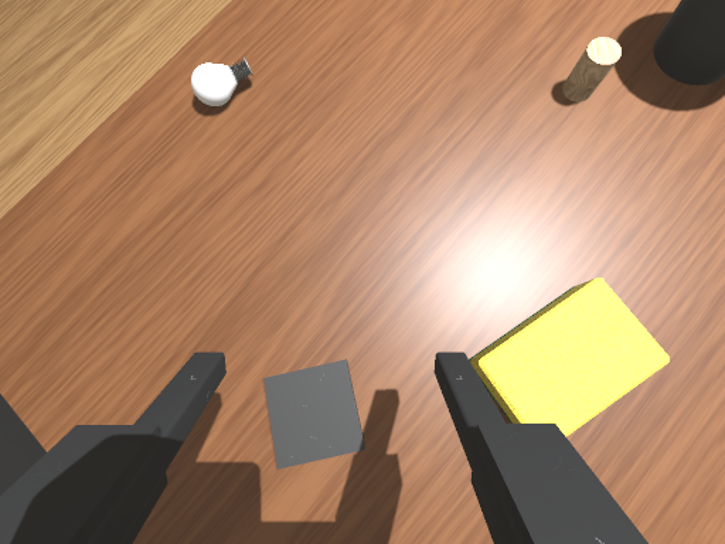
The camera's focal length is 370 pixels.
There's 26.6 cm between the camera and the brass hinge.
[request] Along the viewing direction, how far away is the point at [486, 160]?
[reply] 27.2 cm.
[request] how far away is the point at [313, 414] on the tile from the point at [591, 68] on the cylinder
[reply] 29 cm.
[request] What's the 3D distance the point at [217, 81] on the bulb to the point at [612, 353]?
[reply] 31.4 cm.
